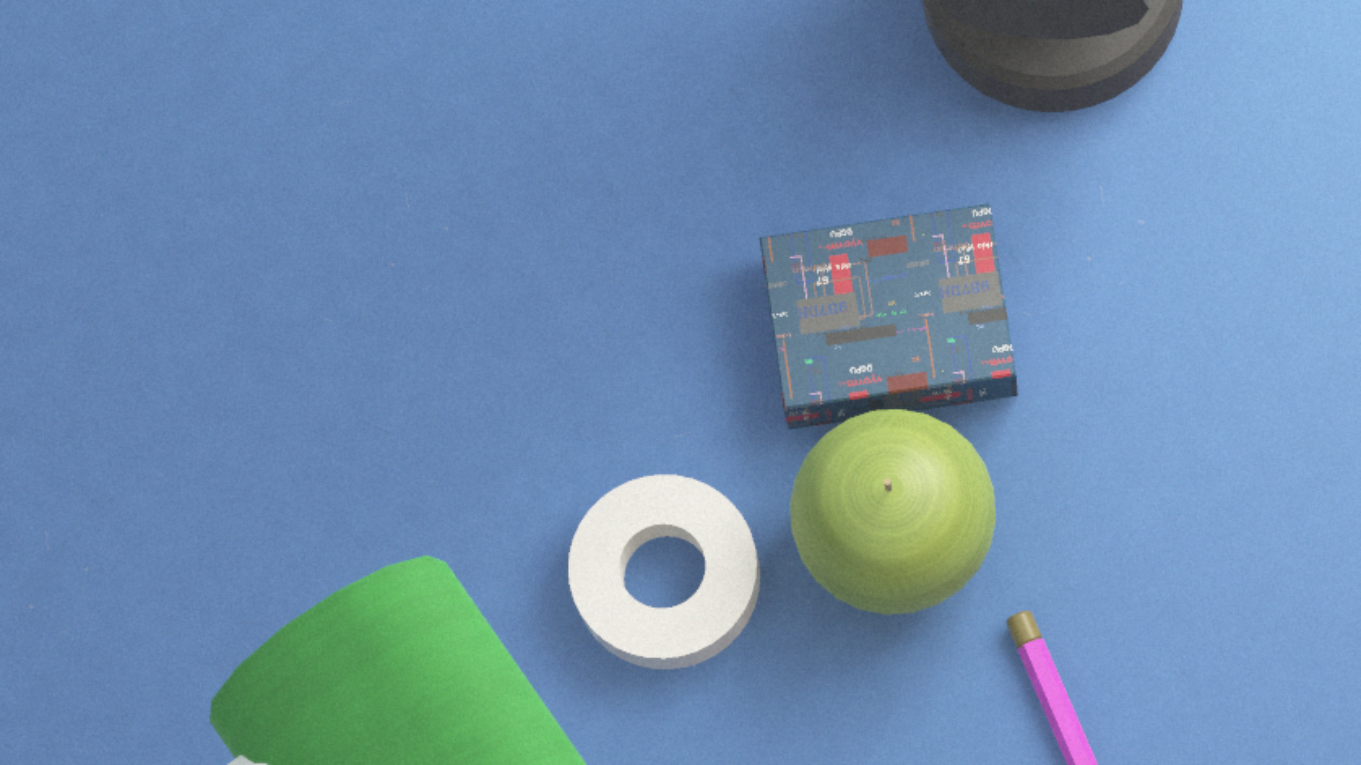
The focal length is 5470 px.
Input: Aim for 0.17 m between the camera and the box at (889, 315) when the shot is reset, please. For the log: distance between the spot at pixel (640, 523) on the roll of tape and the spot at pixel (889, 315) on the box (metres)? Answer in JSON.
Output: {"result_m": 0.12}
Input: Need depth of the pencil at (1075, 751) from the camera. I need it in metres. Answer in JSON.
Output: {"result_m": 2.01}
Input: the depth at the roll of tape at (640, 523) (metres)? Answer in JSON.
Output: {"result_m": 2.02}
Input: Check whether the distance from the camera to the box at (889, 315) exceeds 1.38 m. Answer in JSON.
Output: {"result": true}
